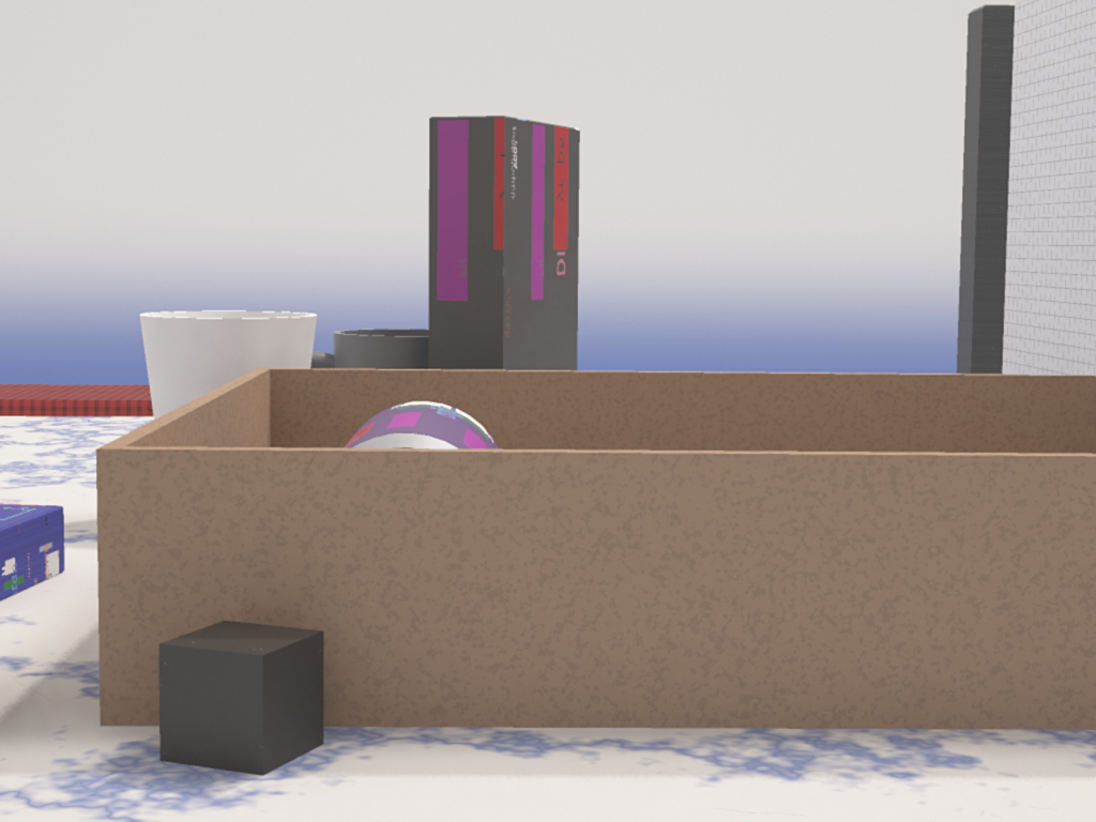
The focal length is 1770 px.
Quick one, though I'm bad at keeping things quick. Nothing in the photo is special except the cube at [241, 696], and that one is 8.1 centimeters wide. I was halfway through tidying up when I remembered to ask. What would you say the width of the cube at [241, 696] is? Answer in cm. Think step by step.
Real size = 8.1 cm, as given
Answer: 8.1 cm
